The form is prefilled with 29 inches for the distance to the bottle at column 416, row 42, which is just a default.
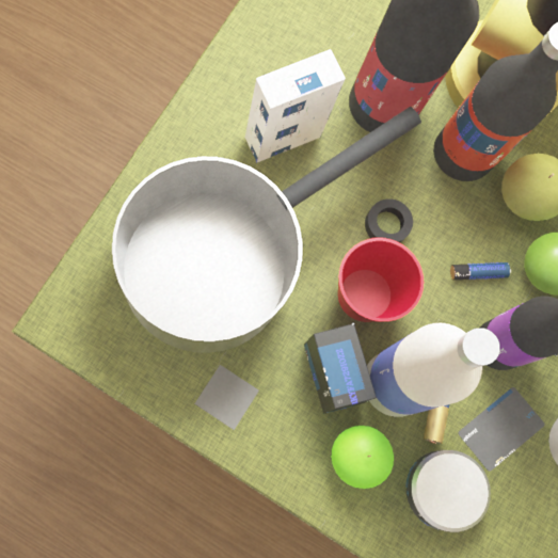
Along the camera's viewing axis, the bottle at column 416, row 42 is 35.4 inches out.
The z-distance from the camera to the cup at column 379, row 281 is 42.7 inches.
